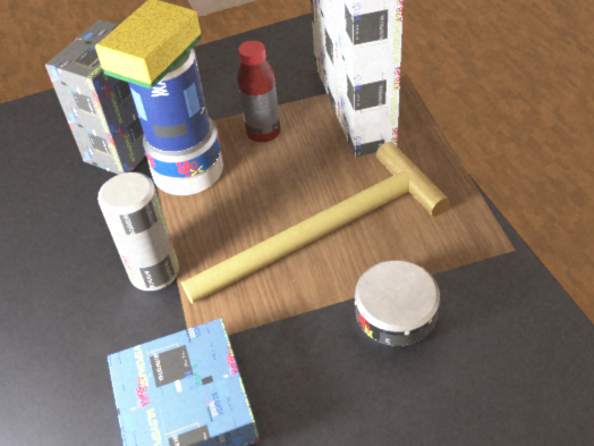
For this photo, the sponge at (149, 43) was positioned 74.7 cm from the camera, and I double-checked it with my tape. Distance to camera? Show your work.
Depth = 74.7 cm (from the question)
There's nothing to calculate: the depth is 74.7 cm.
